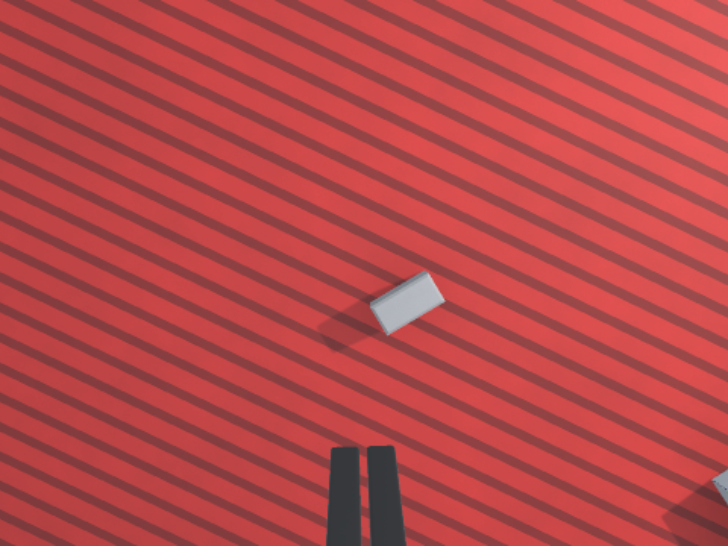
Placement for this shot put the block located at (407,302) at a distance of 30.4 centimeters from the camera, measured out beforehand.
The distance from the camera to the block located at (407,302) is 30.4 centimeters.
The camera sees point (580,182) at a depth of 32.3 centimeters.
